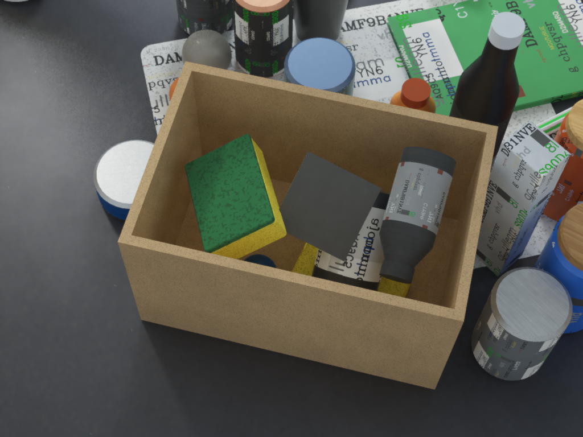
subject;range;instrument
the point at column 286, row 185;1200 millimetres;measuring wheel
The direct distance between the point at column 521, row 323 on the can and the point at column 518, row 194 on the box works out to 130 millimetres.
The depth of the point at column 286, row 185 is 1200 millimetres.
